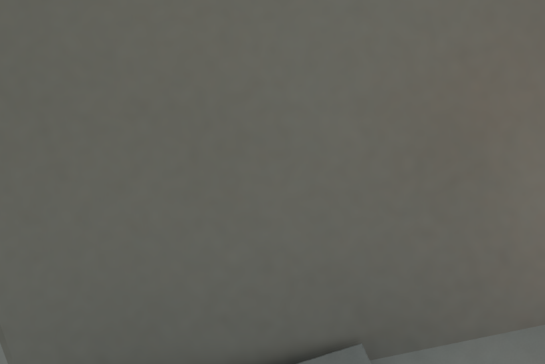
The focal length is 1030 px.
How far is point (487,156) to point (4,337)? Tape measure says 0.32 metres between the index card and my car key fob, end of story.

I'd say 0.199 metres.

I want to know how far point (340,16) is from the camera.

Approximately 0.31 metres.

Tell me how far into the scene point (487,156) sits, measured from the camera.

I'd say 0.381 metres.

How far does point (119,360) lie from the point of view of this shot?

I'd estimate 0.431 metres.

